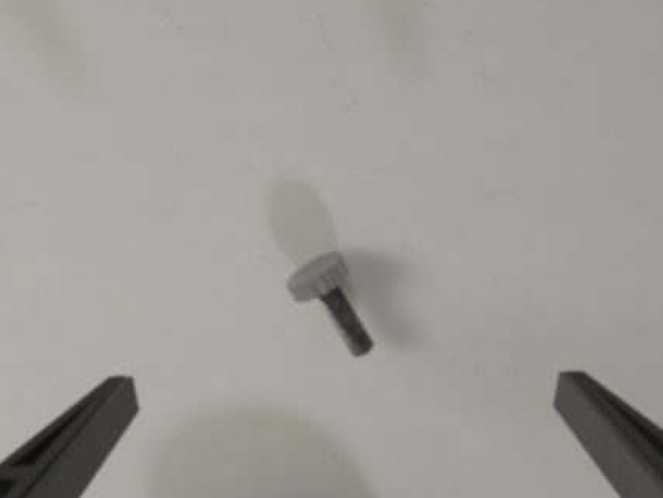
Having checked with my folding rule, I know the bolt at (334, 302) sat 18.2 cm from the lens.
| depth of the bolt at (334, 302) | 18.2 cm |
